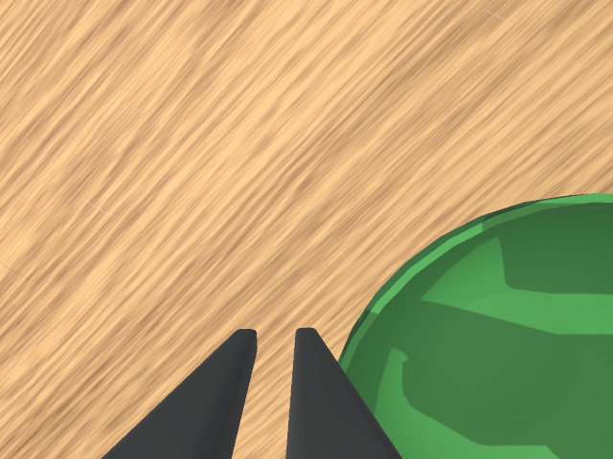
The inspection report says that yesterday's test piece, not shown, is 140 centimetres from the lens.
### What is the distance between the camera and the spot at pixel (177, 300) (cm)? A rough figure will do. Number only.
20

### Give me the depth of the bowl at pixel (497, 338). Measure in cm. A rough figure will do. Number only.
20

